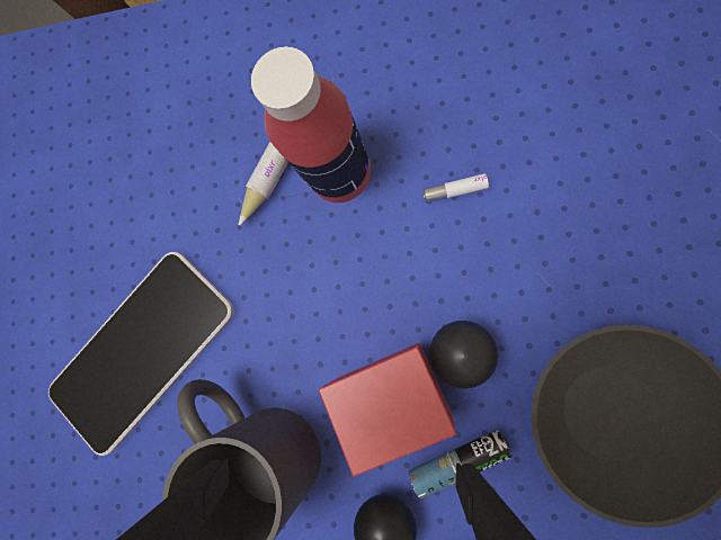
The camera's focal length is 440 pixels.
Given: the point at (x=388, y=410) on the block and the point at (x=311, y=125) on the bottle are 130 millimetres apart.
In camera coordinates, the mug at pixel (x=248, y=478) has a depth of 252 millimetres.
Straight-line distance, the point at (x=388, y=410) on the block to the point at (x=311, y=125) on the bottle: 130 millimetres.
